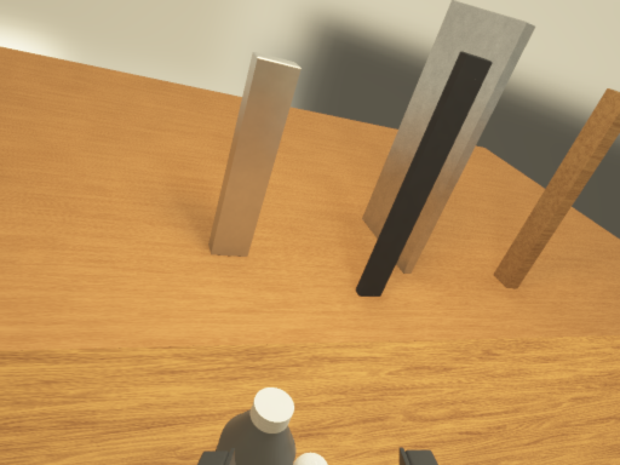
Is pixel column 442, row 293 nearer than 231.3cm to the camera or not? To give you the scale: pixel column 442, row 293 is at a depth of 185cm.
yes

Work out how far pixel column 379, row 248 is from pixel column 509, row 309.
Measured in 3D, the distance from pixel column 379, row 248 to pixel column 509, row 309 is 73.1cm.

